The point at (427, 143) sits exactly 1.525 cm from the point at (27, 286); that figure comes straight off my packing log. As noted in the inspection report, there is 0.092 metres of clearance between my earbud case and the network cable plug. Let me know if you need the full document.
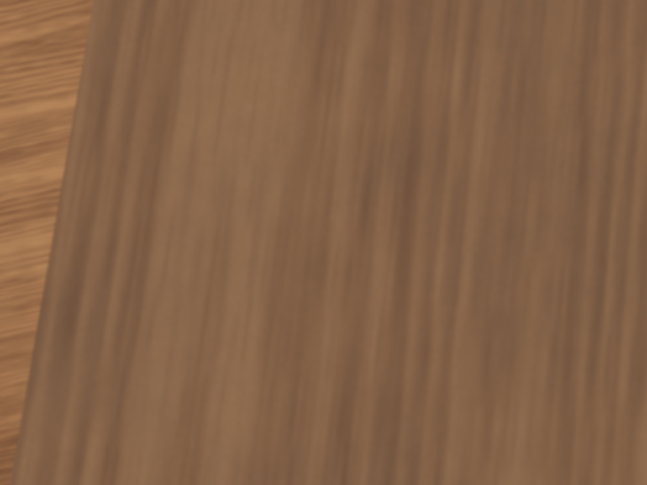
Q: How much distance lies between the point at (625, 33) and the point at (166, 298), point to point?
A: 0.091 metres
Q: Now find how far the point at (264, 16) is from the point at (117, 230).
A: 0.047 metres
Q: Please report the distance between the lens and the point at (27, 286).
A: 2.019 metres
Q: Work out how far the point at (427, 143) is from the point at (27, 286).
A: 1.525 cm can't be right. It looks like about 1.525 metres.
